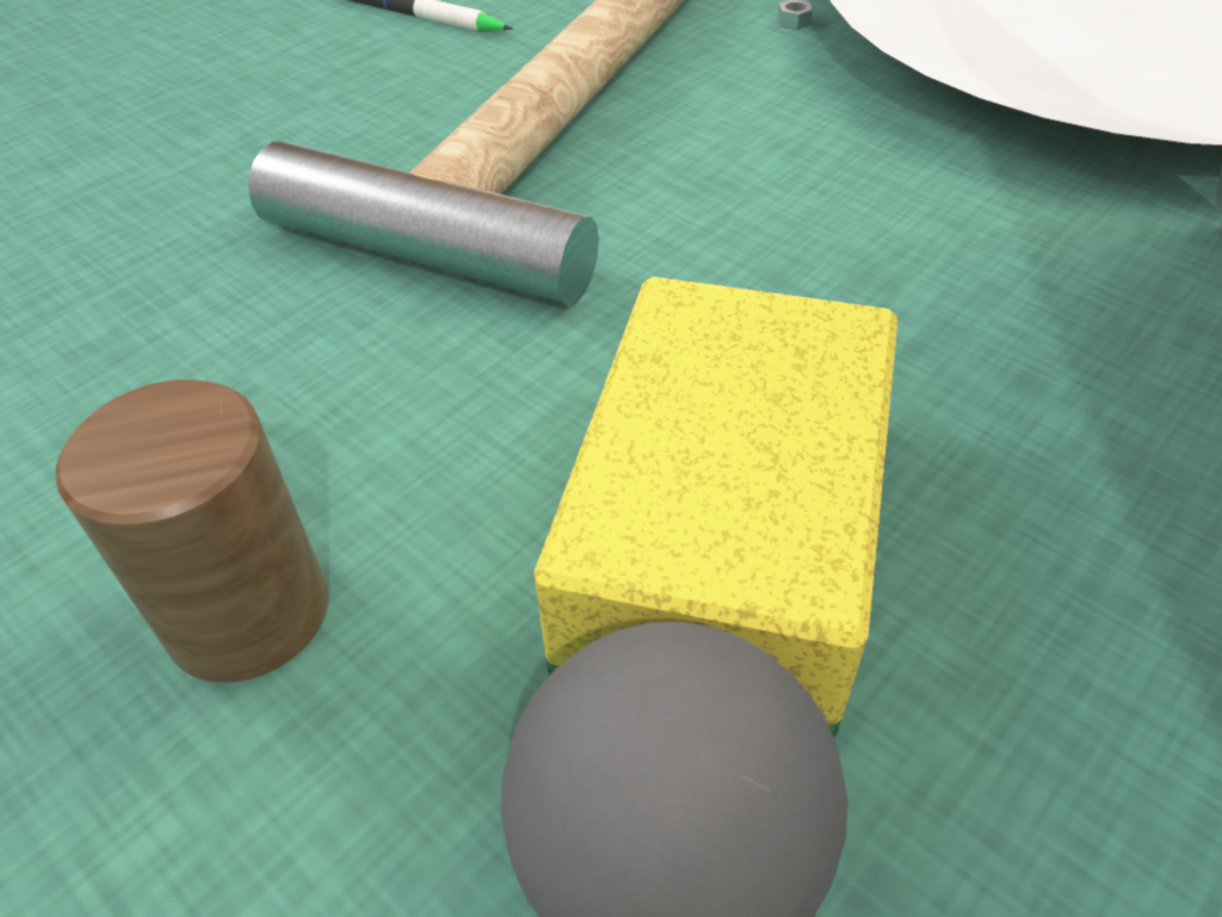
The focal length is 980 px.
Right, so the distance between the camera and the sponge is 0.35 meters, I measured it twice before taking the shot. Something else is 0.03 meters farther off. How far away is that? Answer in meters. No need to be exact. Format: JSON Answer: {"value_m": 0.38}
